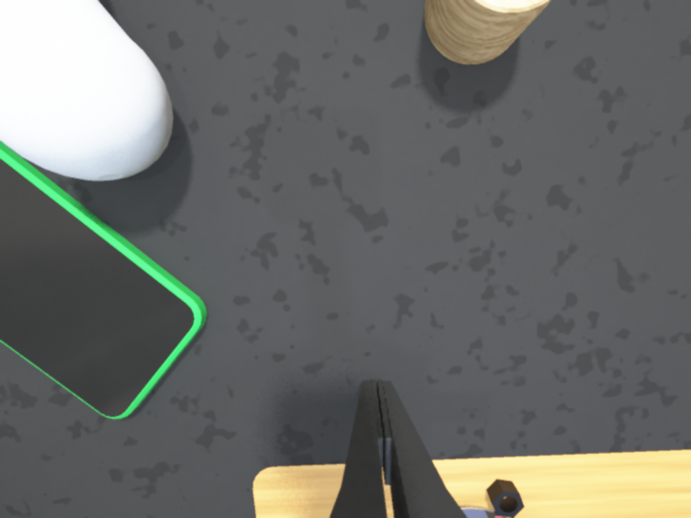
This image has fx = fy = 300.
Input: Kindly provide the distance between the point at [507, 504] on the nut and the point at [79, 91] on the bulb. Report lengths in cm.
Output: Approximately 22.4 cm.
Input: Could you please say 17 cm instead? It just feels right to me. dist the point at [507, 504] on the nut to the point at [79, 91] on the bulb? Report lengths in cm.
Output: Approximately 22.4 cm.
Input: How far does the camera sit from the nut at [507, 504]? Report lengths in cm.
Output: Approximately 14.1 cm.
